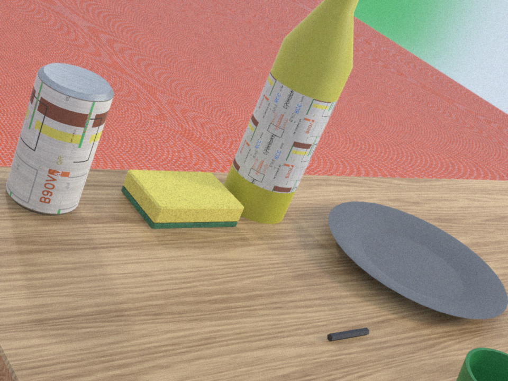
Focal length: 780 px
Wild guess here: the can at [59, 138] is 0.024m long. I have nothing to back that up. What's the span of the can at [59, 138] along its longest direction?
around 0.133m
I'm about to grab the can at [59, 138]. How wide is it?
around 0.064m
